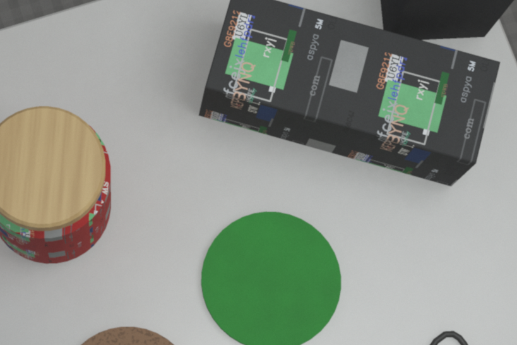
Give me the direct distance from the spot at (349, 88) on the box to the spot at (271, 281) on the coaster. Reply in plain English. That's roughly 15 centimetres.
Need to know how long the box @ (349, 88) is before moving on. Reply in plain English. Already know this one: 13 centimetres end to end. 13 centimetres.
